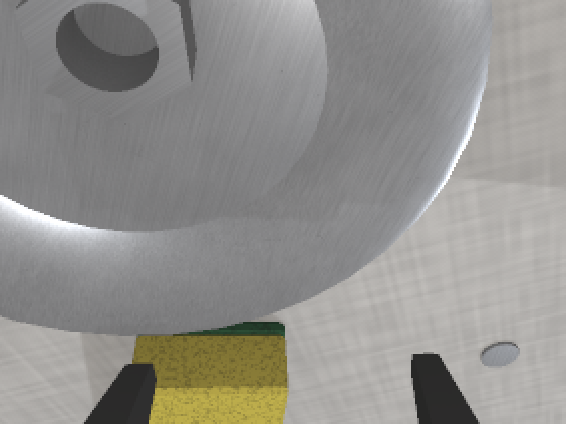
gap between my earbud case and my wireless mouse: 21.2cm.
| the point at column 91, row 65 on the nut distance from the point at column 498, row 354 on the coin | 23.1cm |
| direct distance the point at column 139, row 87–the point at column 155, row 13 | 2.2cm |
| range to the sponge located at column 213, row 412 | 25.1cm |
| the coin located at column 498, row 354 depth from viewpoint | 29.3cm |
